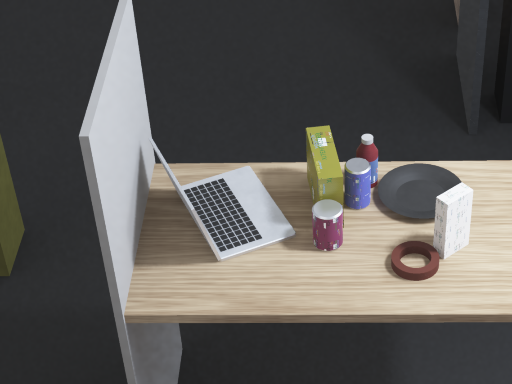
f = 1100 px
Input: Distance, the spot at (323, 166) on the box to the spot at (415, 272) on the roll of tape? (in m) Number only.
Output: 0.34
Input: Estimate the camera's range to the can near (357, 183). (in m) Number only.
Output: 2.74
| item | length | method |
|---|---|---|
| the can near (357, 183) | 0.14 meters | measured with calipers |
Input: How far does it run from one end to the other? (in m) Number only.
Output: 0.14
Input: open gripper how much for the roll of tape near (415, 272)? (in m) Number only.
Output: 0.12
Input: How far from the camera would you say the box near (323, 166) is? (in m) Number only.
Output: 2.82
